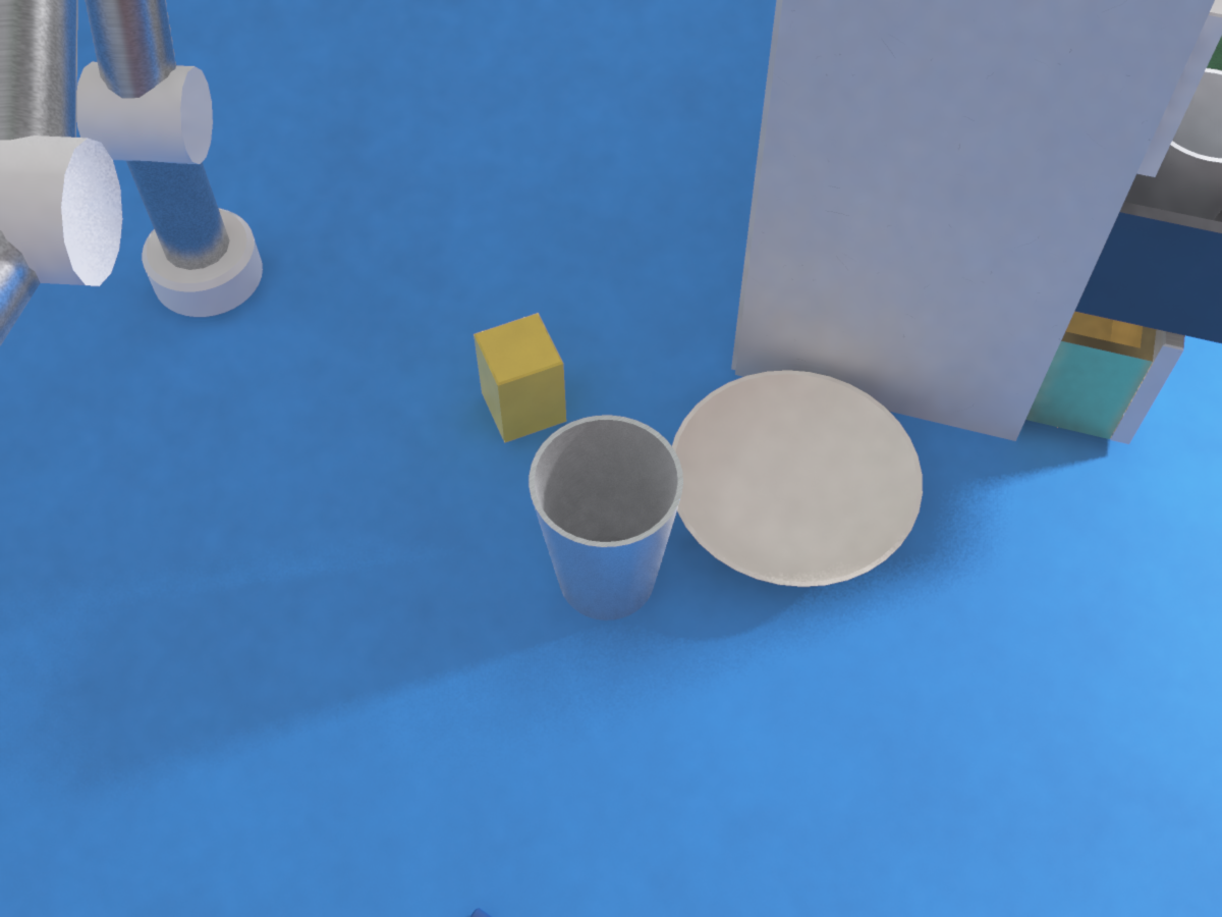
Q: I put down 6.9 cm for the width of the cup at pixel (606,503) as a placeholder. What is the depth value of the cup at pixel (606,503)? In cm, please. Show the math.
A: Real size ≈ 7.9 cm
Opposite edges: (544, 537), (681, 492)
Size in pixels = √((681 − 544)² + (537 − 492)²) = 144 px
Focal length ≈ 1380 px
Distance from the camera = focal length × real size / size in pixels = 1380 × 7.9 / 144 = 75.7 cm
